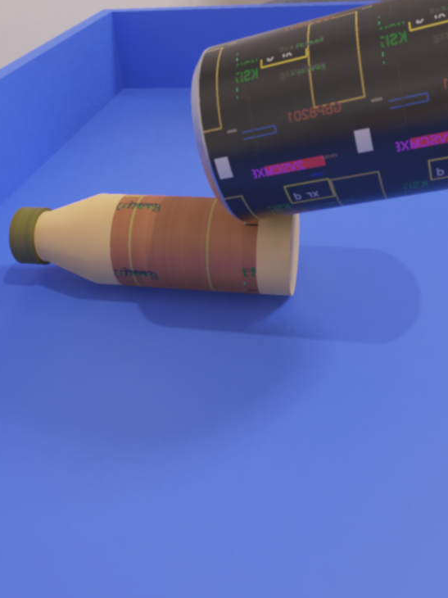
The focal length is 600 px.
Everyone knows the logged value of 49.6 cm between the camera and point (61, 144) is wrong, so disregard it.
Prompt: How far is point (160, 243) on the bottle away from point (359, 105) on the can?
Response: 11.5 cm.

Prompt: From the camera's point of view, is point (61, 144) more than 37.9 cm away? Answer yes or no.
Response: Yes.

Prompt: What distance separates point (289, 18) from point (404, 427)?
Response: 41.4 cm.

